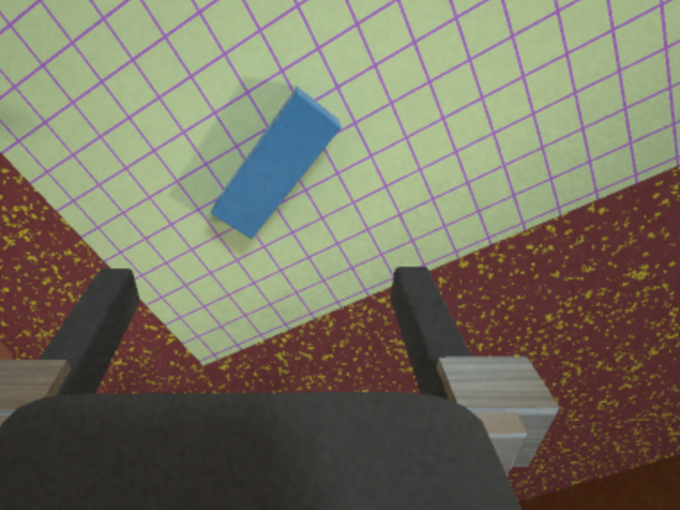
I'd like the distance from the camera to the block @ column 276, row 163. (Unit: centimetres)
22.3 cm
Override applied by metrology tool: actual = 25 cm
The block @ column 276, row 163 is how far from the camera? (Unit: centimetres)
25 cm
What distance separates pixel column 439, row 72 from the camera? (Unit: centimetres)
25.3 cm
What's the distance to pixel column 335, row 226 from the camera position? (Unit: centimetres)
30.1 cm
